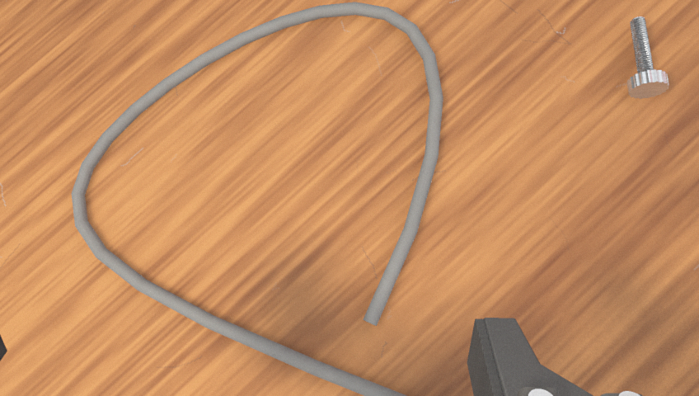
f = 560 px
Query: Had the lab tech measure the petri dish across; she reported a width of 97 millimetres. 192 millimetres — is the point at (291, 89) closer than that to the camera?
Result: nope
